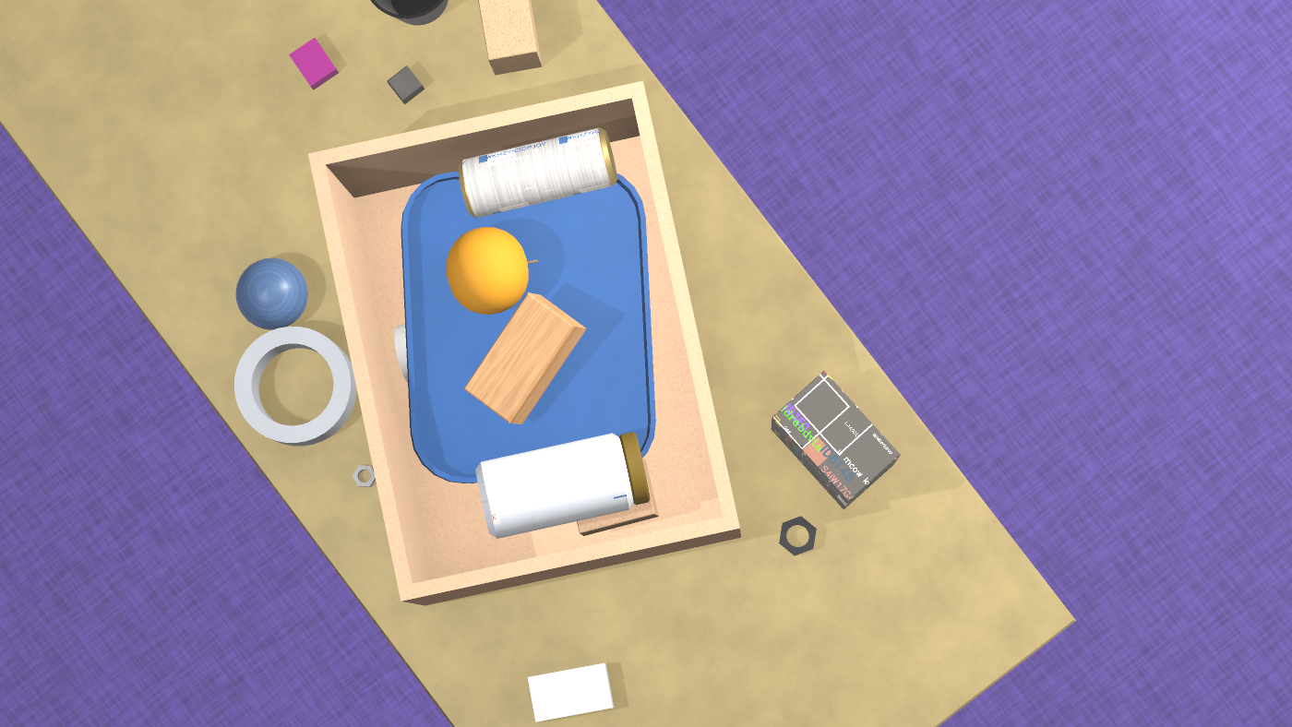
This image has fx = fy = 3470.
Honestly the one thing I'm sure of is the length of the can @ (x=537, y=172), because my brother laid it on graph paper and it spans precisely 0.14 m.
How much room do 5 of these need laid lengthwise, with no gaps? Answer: 0.7 m.
